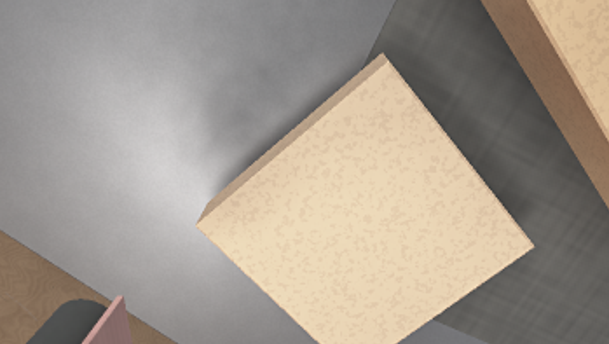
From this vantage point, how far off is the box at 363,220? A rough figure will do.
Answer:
6 inches
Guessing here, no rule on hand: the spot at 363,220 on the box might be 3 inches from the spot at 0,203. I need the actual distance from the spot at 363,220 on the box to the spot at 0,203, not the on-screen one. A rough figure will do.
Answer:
5 inches
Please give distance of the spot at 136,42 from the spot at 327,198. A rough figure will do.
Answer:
3 inches
